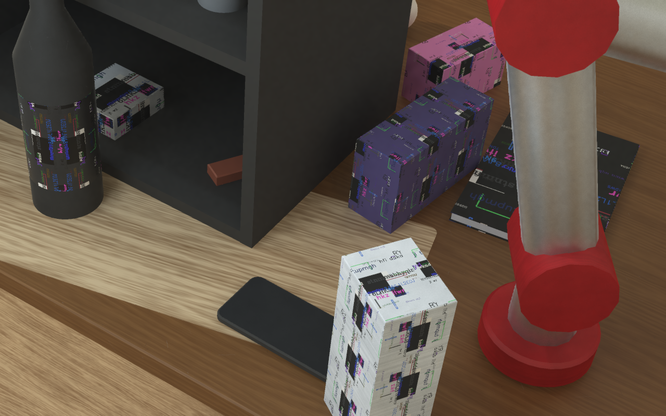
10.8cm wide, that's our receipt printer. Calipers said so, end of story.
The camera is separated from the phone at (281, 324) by 103.2cm.
